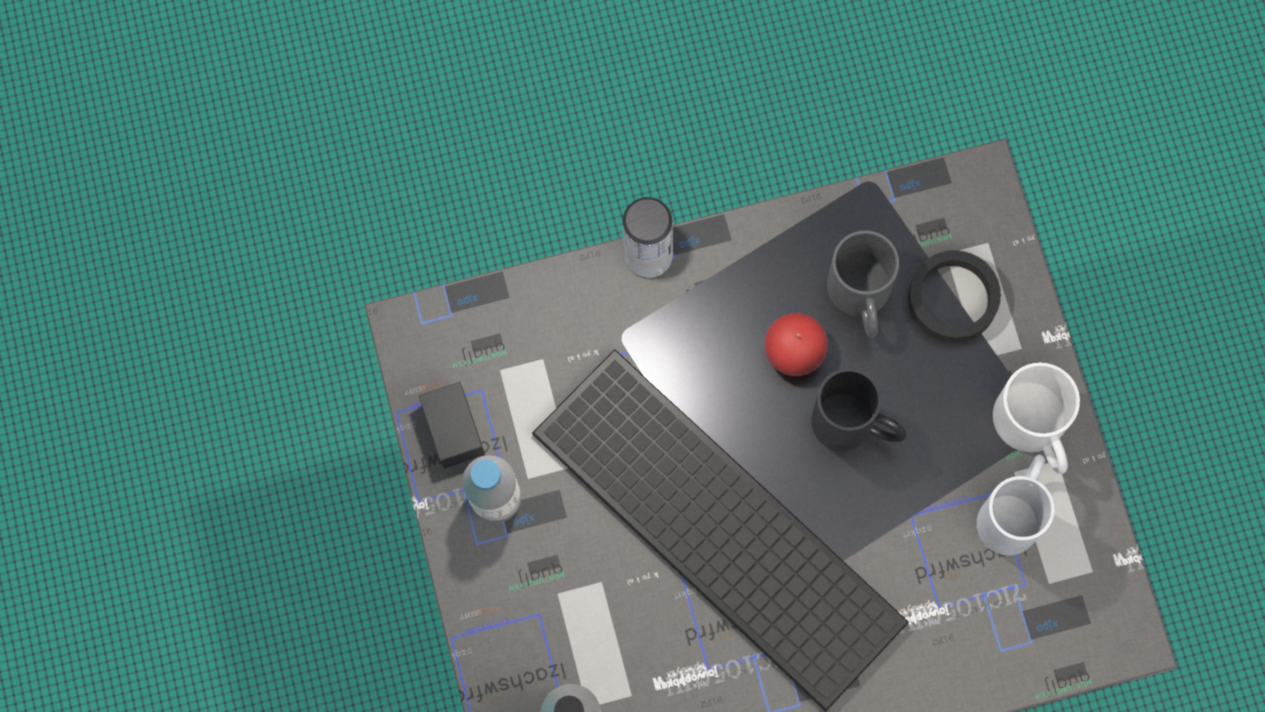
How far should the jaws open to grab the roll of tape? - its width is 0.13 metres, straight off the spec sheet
0.13 metres
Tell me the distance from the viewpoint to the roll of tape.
3.25 metres
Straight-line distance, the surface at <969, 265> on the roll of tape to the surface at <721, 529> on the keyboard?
0.53 metres
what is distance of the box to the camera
3.17 metres
